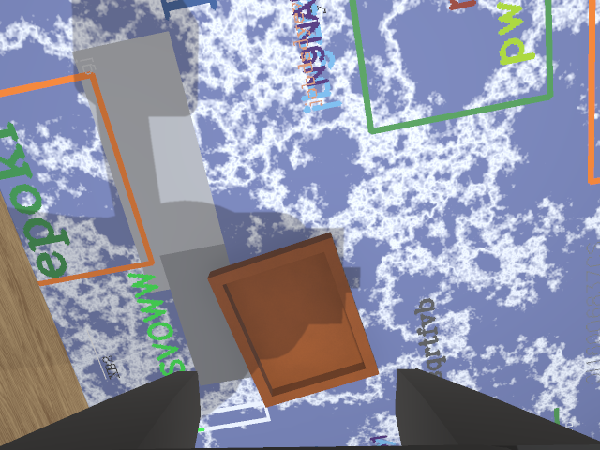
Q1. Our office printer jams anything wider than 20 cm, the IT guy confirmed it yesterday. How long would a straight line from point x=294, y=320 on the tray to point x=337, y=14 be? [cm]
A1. 19.8 cm.

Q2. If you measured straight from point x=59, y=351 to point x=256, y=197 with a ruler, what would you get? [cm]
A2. 97.6 cm.

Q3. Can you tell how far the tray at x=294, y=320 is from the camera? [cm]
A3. 32.1 cm.

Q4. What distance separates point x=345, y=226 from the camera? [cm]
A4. 30.3 cm.

